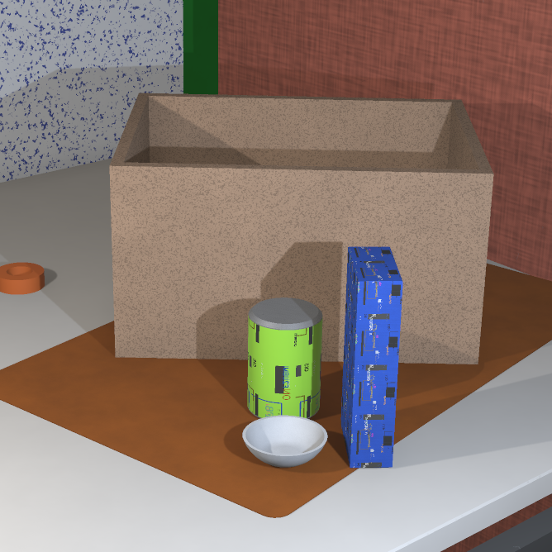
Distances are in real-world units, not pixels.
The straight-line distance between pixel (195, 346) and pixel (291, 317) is 0.19m.
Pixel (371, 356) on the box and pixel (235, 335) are 0.28m apart.
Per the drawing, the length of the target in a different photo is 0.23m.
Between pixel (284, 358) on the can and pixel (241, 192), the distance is 0.2m.
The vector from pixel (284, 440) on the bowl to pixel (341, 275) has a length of 0.22m.
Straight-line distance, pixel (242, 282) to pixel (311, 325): 0.16m.
